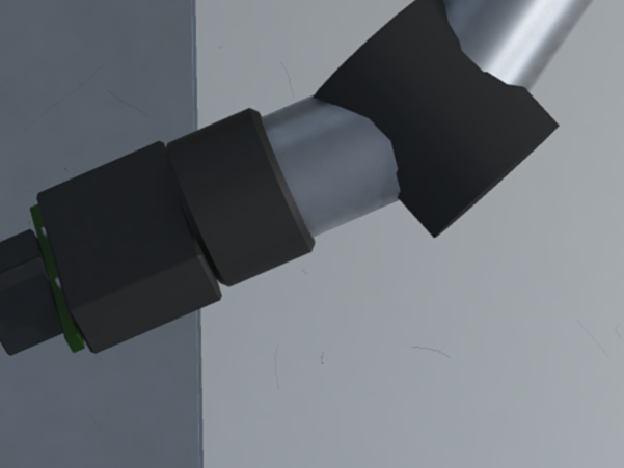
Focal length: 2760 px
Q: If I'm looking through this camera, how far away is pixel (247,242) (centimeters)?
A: 117.6 cm.
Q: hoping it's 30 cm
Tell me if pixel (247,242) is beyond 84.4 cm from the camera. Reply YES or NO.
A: YES.
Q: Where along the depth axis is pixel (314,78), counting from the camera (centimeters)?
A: 151.9 cm.
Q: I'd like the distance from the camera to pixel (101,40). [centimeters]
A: 228.9 cm.
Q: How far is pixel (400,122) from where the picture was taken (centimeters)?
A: 116.8 cm.
